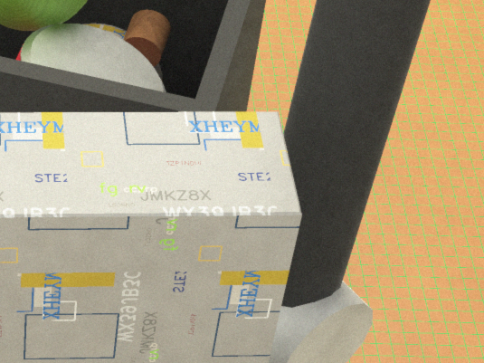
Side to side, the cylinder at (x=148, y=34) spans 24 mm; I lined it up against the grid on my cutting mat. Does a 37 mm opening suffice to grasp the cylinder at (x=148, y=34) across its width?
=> Yes
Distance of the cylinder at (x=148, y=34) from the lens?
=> 840 mm
